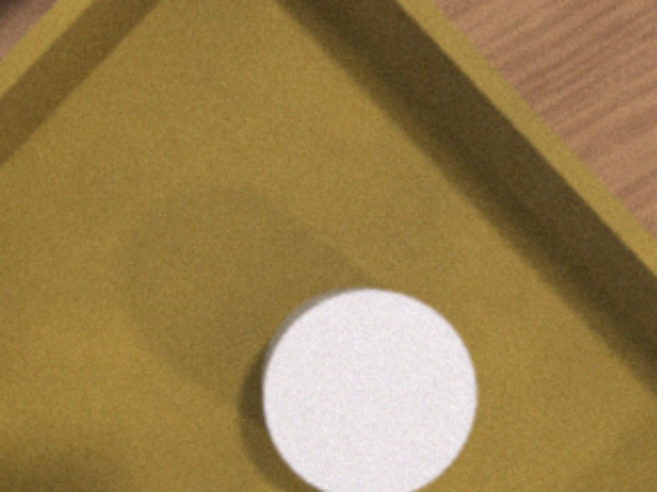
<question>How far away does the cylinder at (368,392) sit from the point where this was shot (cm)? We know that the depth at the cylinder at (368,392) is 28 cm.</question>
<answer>28</answer>
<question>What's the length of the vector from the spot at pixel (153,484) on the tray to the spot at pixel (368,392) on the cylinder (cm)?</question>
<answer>9</answer>
